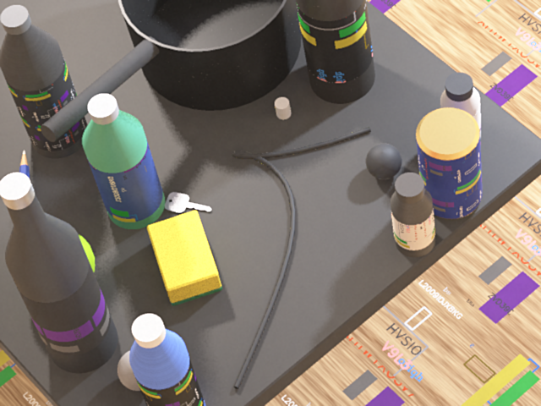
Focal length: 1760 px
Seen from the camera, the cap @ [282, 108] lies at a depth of 1.99 meters.
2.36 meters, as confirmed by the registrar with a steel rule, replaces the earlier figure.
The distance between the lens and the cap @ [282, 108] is 2.36 meters.
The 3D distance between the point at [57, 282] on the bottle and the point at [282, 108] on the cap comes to 0.48 meters.
